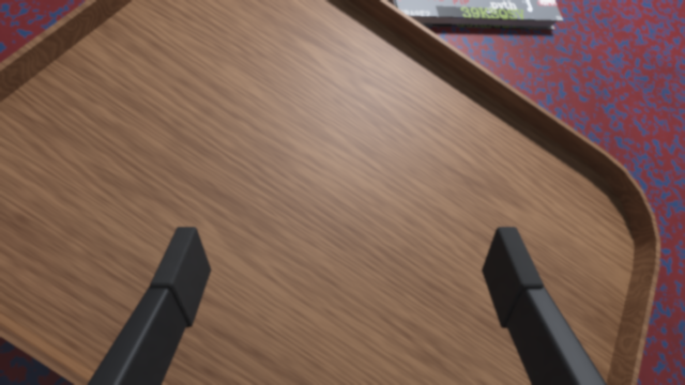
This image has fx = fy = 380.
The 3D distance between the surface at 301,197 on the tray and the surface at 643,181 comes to 8.8 inches.
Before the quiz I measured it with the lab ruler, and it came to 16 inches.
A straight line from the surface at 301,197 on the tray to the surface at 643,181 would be 16 inches long.
